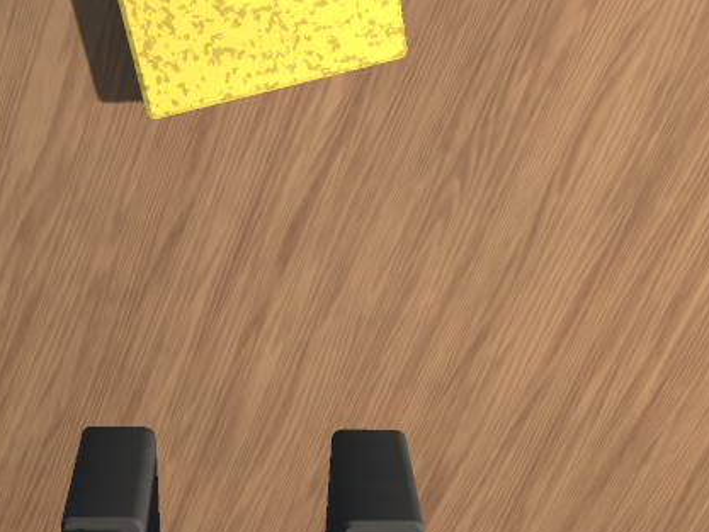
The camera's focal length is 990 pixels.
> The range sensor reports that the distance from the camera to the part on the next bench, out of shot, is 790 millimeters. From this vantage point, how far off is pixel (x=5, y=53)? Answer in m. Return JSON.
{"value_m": 0.413}
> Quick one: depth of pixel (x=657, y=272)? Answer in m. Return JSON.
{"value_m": 0.534}
